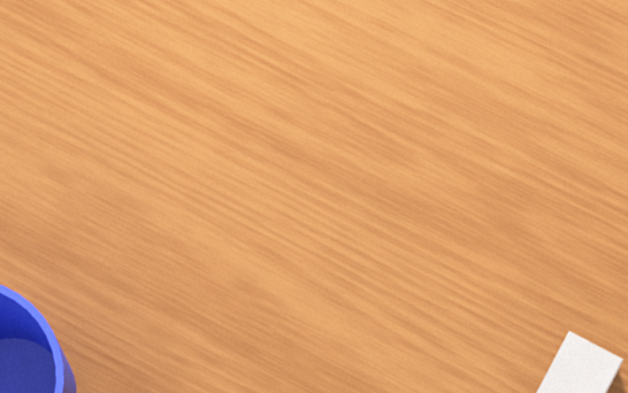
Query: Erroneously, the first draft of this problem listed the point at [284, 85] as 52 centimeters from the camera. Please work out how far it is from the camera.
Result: Its depth is about 99.9 centimeters.
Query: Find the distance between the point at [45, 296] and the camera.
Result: Roughly 99.2 centimeters from the viewpoint.
